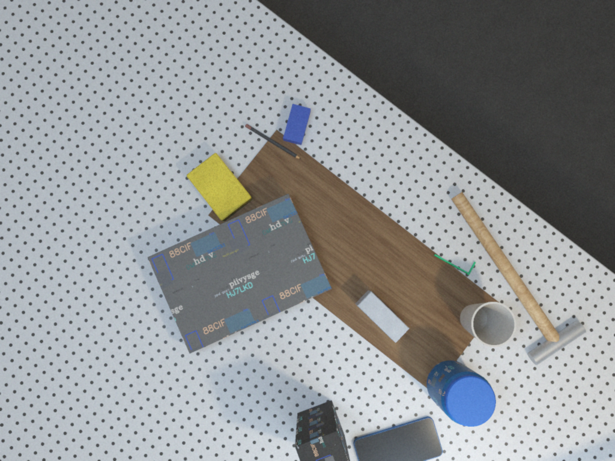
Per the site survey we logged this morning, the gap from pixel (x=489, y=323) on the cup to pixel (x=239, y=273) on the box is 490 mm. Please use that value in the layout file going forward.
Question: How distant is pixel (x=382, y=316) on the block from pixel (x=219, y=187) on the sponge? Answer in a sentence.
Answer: It comes to 396 mm.

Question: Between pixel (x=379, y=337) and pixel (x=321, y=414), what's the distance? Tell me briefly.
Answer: 189 mm

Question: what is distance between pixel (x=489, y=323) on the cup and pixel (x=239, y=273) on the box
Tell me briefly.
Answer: From what you told me, 490 mm.

